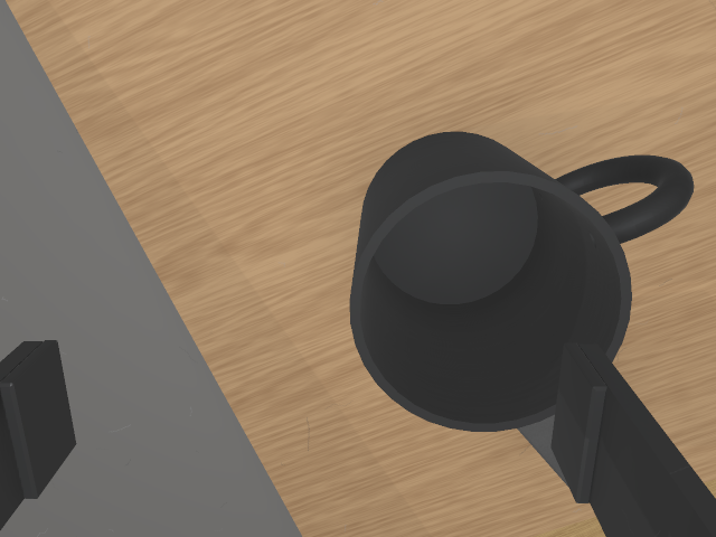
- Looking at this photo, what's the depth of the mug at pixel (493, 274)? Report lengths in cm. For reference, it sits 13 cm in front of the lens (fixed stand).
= 13
